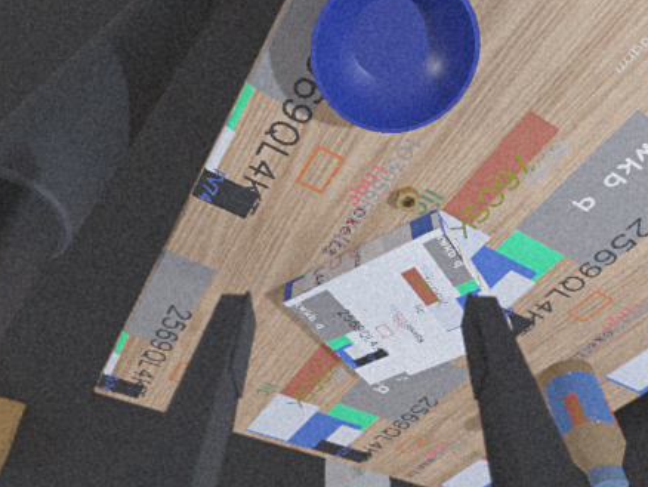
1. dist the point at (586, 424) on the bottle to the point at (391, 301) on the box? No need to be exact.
0.22 metres
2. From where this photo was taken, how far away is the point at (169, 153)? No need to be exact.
1.46 metres
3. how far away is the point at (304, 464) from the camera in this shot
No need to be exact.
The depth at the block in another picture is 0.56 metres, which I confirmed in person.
2.56 metres
